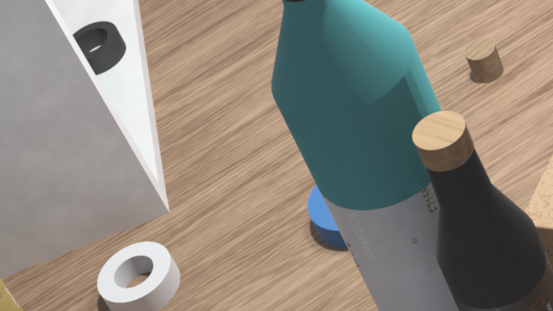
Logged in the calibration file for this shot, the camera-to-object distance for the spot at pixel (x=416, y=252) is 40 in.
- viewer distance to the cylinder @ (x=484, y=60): 49.6 in
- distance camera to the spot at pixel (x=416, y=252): 40 in
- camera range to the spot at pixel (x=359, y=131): 37.4 in
